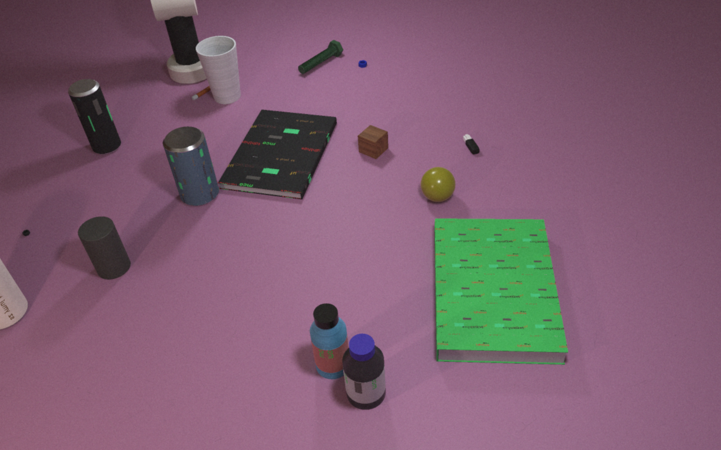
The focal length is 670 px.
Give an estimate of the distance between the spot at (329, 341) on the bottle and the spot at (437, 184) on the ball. about 14.1 inches
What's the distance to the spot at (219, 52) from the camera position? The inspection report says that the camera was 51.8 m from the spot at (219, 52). It looks closer to 51.8 inches, so I'd double-check that 51.8 m.
